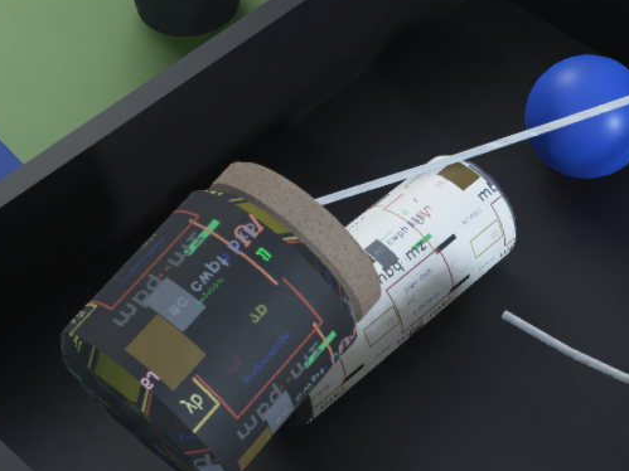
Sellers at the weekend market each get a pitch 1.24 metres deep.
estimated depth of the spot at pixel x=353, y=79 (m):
0.79
